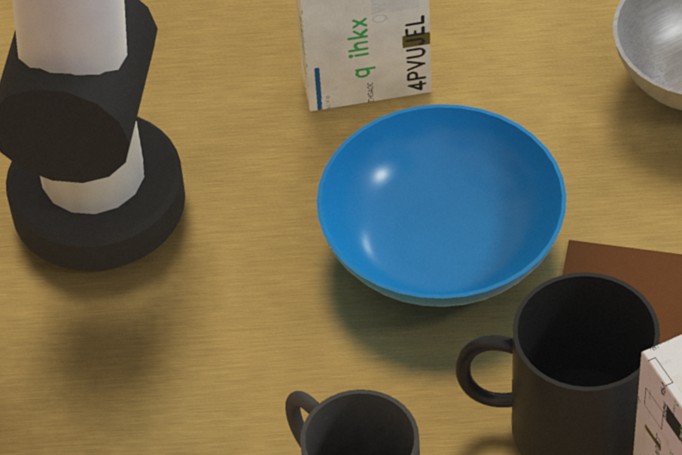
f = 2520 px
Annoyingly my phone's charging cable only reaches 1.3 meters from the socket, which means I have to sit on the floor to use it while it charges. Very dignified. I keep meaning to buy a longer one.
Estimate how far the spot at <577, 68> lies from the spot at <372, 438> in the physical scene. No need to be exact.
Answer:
It comes to 0.4 meters.
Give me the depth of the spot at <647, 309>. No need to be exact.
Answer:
I'd say 1.6 meters.
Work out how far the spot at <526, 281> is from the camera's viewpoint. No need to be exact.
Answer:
It's roughly 1.7 meters from the lens.
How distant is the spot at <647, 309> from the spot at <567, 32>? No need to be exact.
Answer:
About 0.4 meters apart.
